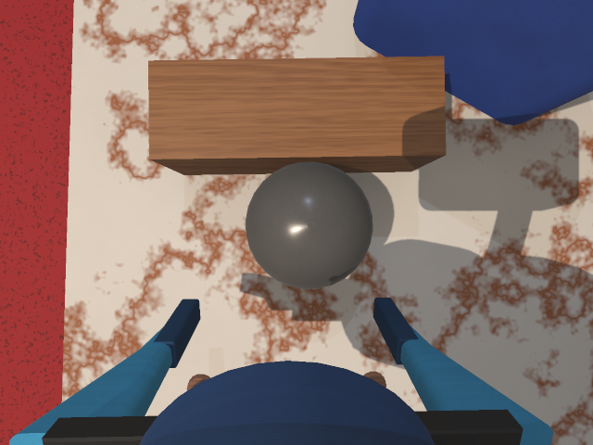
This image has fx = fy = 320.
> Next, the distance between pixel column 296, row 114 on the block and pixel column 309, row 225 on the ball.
approximately 49 millimetres
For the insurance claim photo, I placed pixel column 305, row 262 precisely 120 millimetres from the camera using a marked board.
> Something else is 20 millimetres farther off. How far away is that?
140 millimetres
